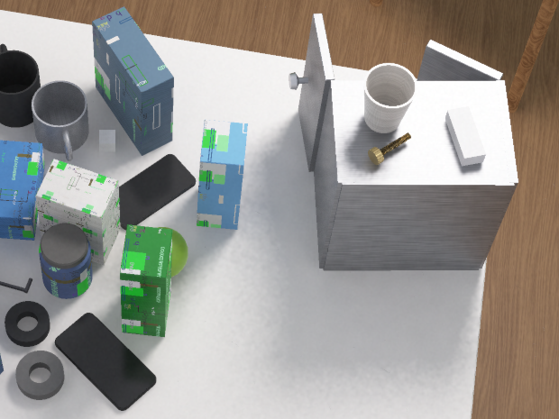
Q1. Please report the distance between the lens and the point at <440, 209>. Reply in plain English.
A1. Depth: 2.19 m.

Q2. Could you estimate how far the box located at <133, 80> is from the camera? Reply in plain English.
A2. Depth: 2.27 m.

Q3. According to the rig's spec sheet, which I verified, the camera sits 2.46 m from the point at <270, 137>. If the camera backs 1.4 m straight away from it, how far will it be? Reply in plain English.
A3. It works out to 3.86 m.

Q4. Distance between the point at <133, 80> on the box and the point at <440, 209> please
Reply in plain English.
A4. It comes to 0.49 m.

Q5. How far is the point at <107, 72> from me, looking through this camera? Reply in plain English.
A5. That's 2.37 m.

